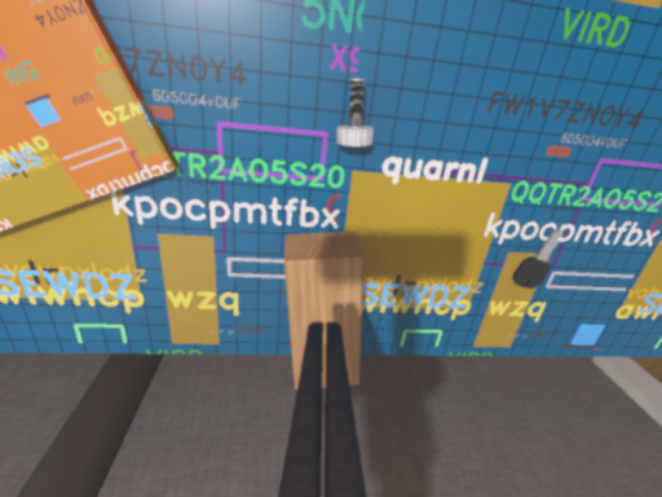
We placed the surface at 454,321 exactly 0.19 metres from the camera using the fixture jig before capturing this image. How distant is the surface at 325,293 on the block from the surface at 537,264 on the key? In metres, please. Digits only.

0.12

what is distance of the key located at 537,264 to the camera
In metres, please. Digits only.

0.18

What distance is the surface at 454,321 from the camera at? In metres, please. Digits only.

0.19

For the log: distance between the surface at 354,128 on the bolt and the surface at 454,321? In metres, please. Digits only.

0.12

